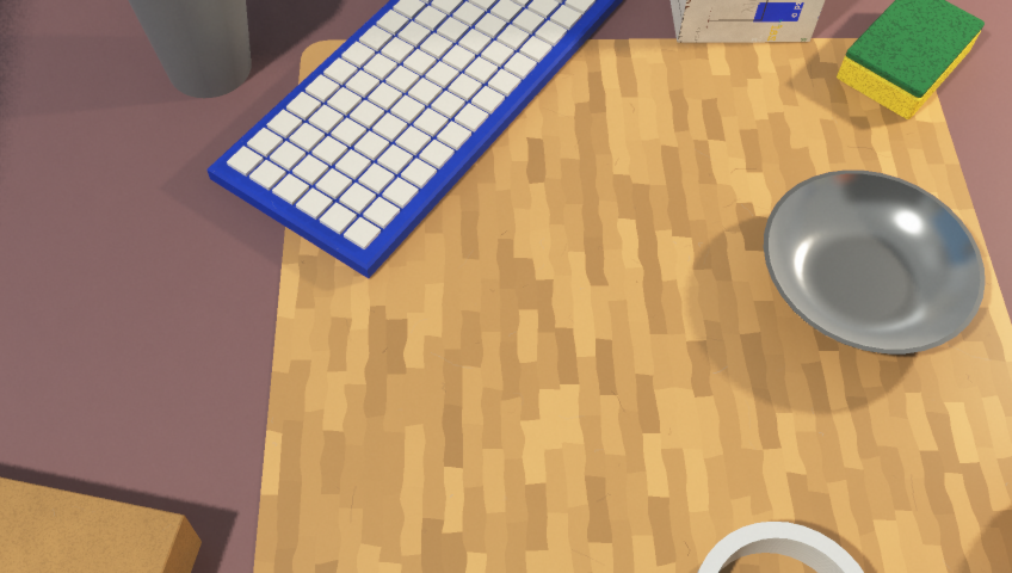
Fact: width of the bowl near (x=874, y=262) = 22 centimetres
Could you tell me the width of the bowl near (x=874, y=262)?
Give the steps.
Actual span = 22.0 cm (your figure)
So the width is 22.0 cm.
